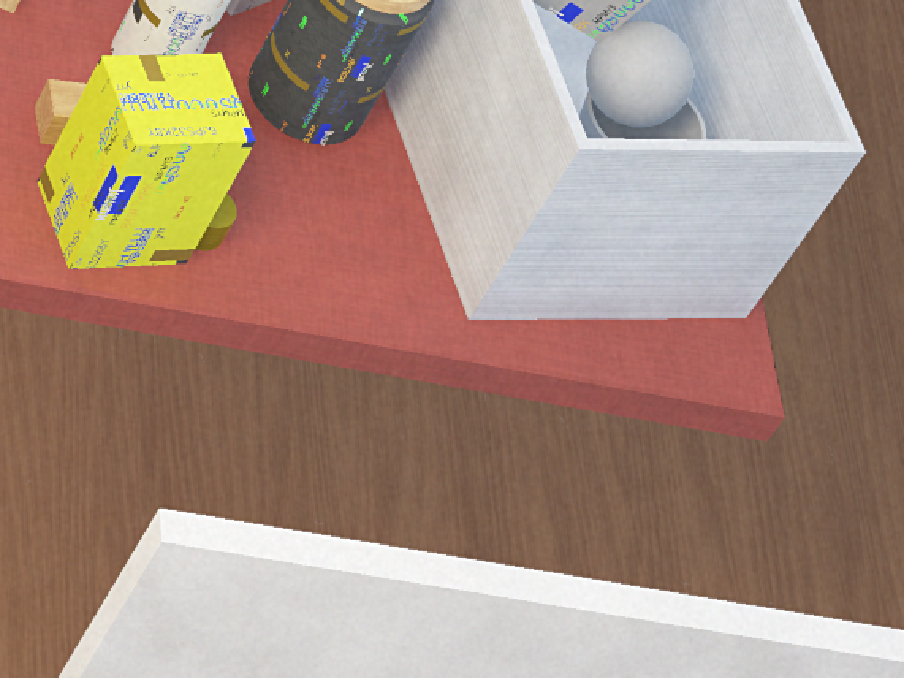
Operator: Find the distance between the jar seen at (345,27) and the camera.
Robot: 2.71 meters.
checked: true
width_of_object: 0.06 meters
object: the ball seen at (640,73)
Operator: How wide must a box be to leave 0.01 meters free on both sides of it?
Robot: 0.08 meters.
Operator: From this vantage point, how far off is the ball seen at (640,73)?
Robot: 2.52 meters.
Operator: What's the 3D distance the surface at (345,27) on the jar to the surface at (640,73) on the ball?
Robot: 0.17 meters.
